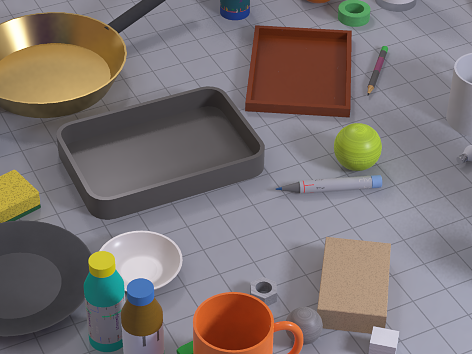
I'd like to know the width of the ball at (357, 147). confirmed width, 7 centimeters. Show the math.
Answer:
Real size = 7.0 cm (your figure)
No estimate is needed, so the answer is 7.0 cm.
